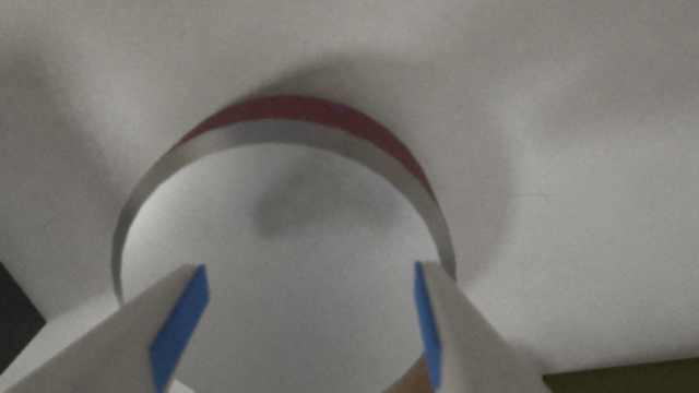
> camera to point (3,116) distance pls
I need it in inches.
Roughly 5.6 inches from the viewpoint.
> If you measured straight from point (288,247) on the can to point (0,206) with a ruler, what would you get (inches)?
Straight line: 3.8 inches.
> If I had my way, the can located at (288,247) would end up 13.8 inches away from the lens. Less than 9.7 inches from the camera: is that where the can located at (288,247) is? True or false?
True.
